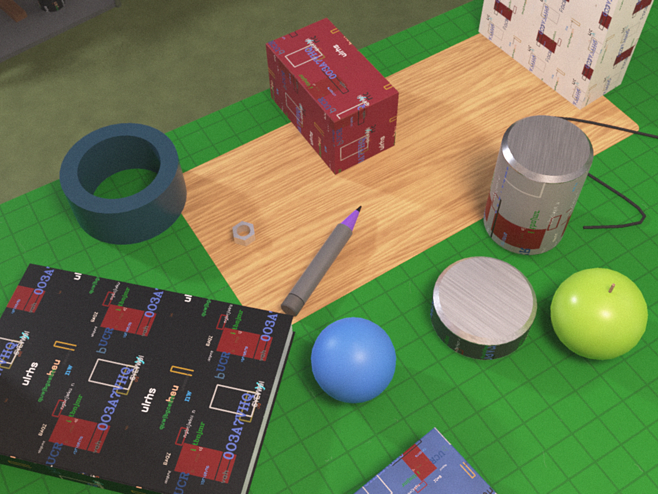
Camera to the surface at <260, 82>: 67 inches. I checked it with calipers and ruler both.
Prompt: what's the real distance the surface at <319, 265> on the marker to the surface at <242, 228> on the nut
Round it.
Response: 3 inches

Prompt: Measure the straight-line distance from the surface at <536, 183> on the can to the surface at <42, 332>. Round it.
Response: 13 inches

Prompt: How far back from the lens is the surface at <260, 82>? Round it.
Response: 67 inches

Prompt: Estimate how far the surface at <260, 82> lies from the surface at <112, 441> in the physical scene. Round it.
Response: 52 inches

